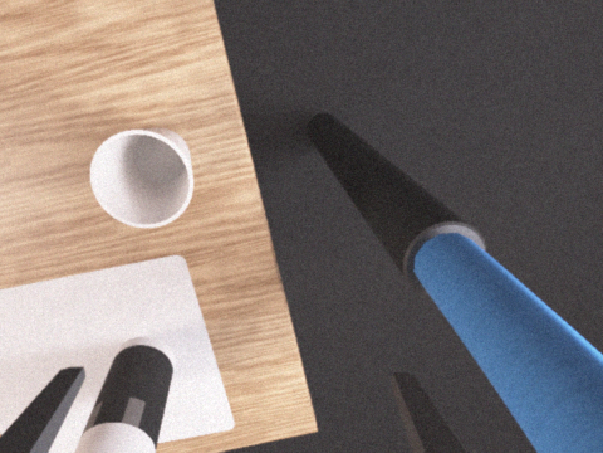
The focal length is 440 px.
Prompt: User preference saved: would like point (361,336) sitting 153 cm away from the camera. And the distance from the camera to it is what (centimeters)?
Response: 148.9 cm

